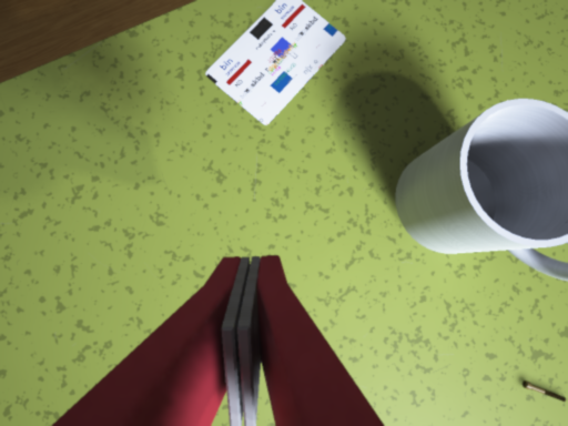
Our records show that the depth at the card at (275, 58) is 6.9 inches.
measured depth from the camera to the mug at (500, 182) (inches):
6.5
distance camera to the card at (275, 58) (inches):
6.9
